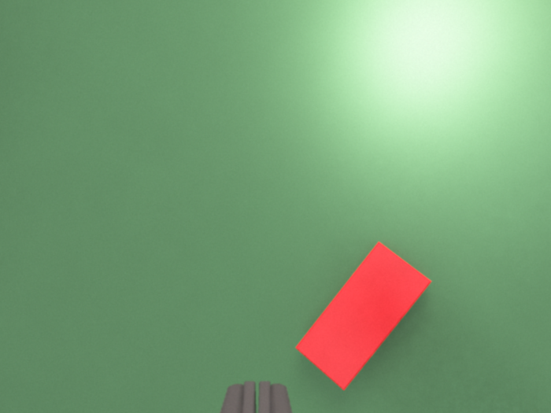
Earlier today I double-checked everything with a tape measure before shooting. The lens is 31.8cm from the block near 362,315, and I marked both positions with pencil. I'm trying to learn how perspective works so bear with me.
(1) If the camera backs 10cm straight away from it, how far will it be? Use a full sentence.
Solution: Going by the figure you gave, it's 41.8cm.
